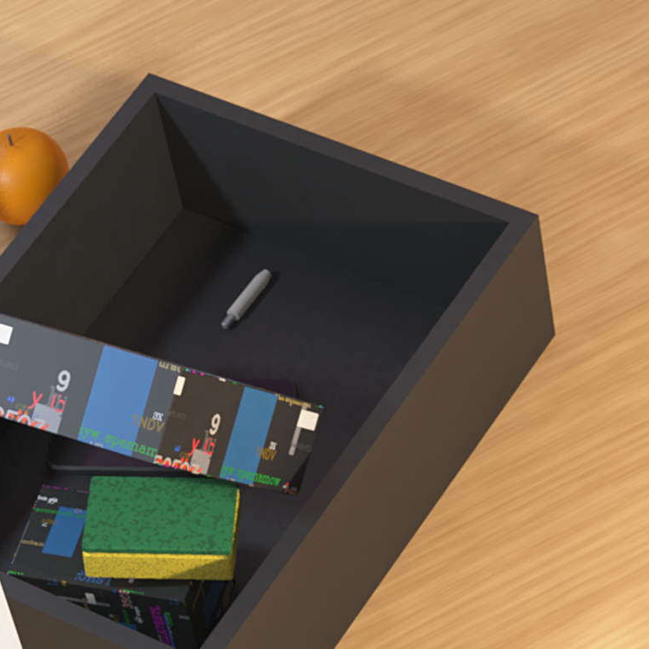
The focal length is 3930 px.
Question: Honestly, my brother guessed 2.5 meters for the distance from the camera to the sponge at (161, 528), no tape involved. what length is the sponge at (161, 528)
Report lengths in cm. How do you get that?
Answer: Distance ≈ 238.3 cm
Edges: (85, 526), (238, 529)
Span in pixels = √((238 − 85)² + (529 − 526)²) = 153 px
Real span = distance × span in pixels / focal length = 238.3 × 153 / 3930 = 9.3 cm
